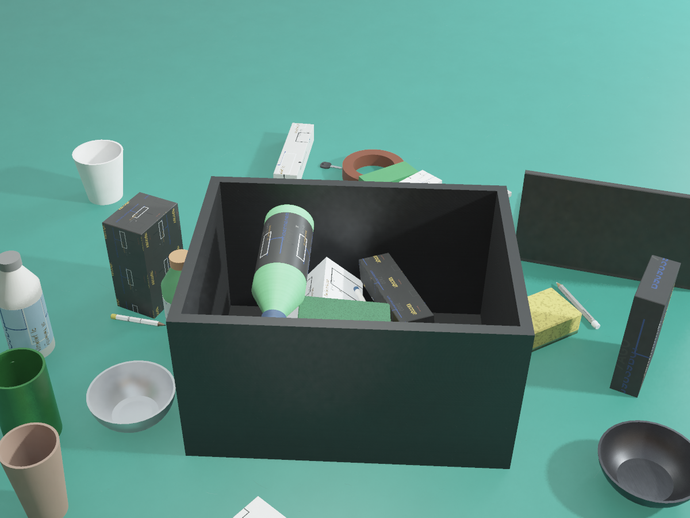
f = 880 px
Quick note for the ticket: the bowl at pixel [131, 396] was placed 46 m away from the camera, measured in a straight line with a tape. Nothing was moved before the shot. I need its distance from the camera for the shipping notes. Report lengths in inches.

About 45.9 inches, going by the photo. Is 46 m a typo?

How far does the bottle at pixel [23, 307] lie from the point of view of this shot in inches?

about 46 inches

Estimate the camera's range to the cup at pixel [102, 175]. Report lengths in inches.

about 58.7 inches

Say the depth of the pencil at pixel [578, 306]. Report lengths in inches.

about 51.9 inches

